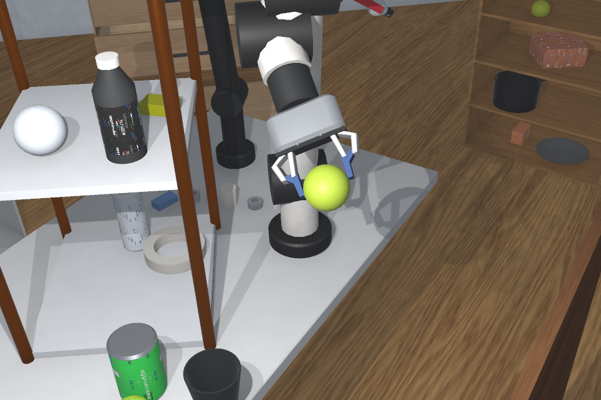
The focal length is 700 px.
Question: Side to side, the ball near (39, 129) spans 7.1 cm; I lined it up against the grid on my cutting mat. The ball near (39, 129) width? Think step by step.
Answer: Actual span ~ 7.1 cm (your figure)
So the width is 7.1 cm.
